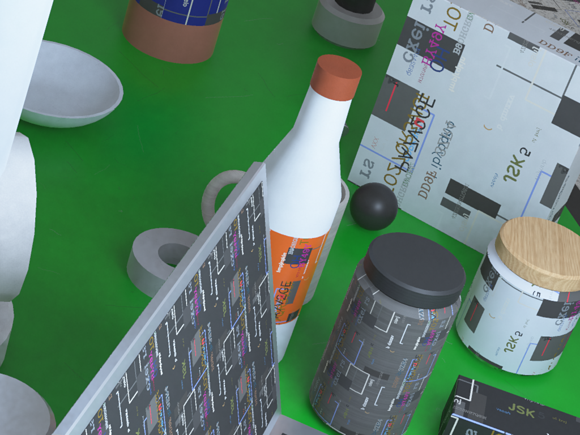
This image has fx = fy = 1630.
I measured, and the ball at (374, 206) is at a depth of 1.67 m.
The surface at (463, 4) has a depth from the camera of 1.64 m.
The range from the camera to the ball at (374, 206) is 1.67 m.
